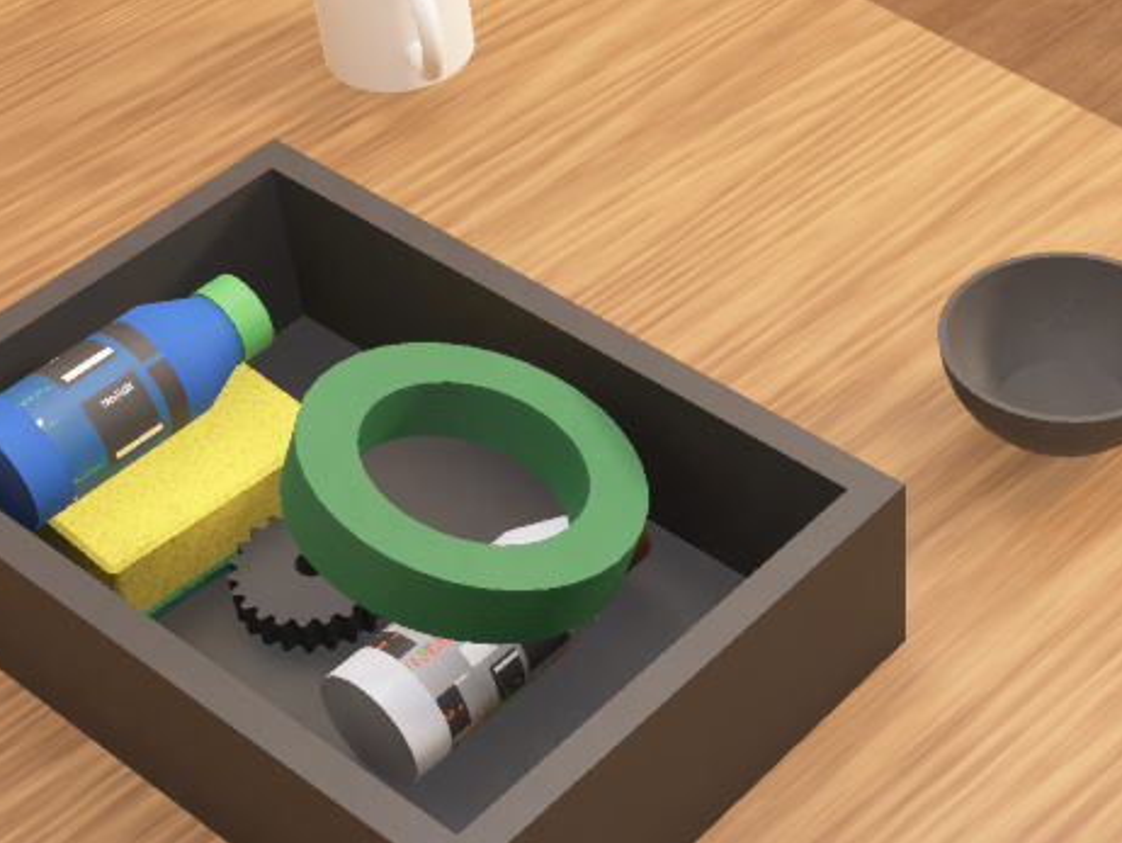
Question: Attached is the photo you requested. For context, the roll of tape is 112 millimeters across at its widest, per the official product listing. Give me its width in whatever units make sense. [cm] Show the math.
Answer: Real size ~ 11.2 cm (from the question)
So the width is 11.2 cm.
